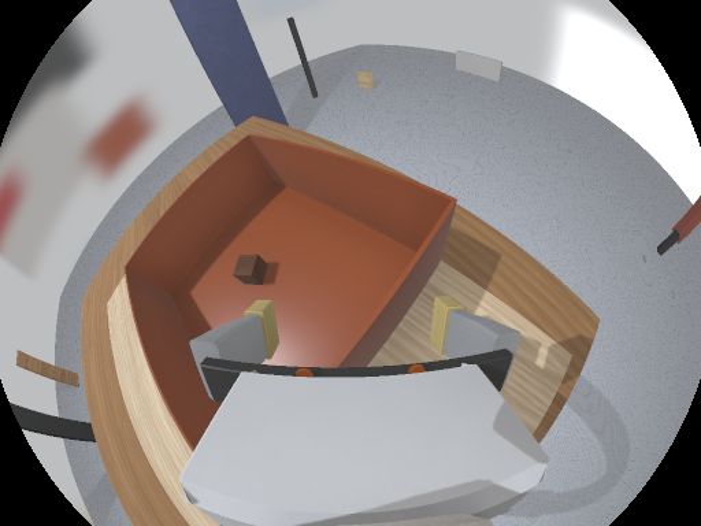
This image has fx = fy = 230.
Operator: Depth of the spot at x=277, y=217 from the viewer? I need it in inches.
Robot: 9.8 inches
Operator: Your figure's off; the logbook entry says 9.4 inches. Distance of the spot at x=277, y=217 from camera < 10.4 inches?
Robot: yes
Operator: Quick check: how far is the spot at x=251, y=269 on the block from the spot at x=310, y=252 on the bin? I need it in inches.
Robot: 2.2 inches
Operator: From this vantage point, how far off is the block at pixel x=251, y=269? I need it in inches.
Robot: 7.3 inches
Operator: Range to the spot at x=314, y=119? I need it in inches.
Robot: 64.4 inches
